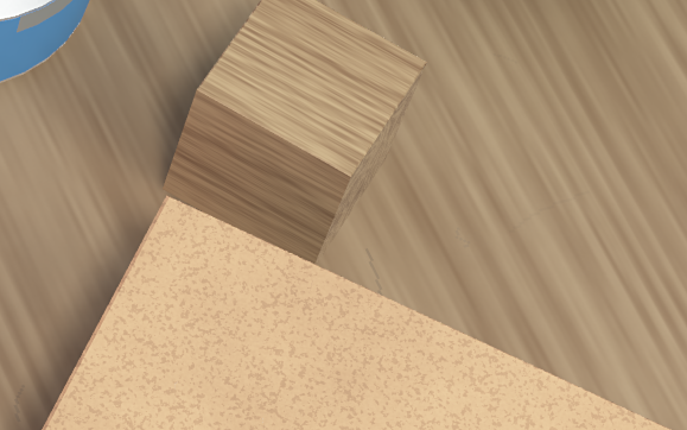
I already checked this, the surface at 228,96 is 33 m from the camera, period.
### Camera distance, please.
It looks closer to 33 in, so I'd double-check that 33 m.

